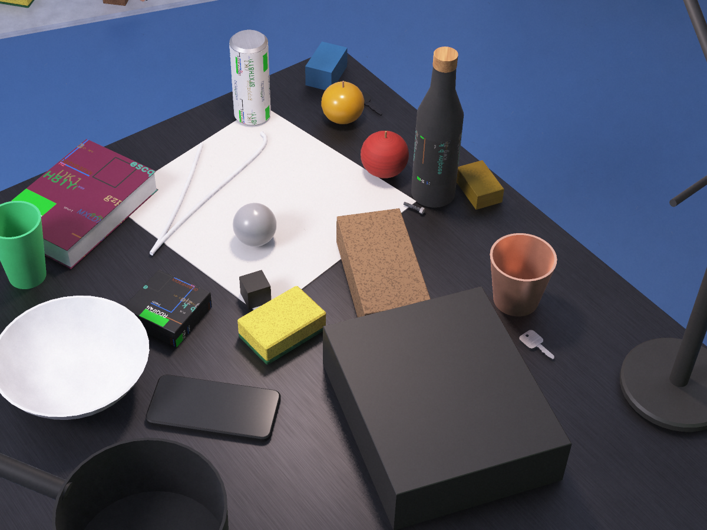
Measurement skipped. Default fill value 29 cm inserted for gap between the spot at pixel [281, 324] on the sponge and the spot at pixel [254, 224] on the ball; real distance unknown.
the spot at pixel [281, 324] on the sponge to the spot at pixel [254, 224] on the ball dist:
15.6 cm
